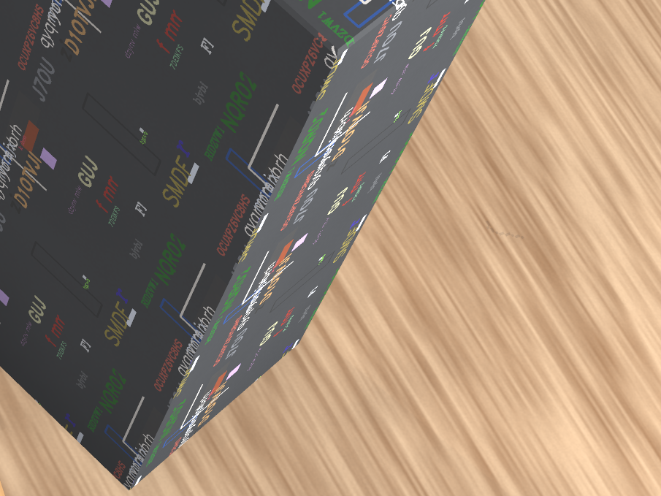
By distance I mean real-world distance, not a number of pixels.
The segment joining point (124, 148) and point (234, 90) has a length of 0.04 meters.
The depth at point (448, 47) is 0.53 meters.
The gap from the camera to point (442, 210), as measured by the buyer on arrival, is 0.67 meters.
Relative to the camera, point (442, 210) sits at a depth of 0.67 meters.
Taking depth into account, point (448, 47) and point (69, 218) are 0.09 meters apart.
